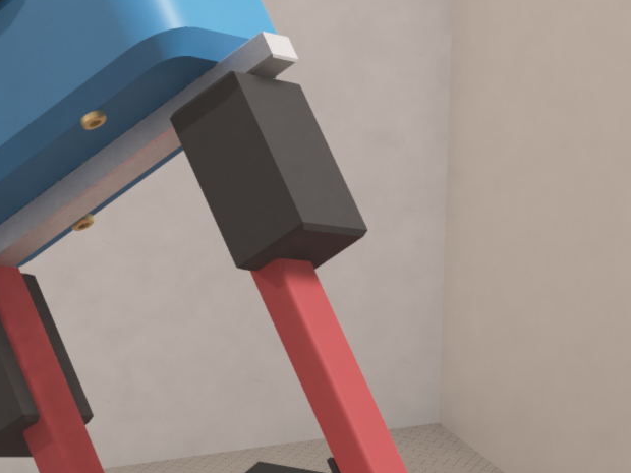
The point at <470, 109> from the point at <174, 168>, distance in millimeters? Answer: 398
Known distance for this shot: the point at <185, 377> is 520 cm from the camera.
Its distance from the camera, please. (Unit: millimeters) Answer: 5200
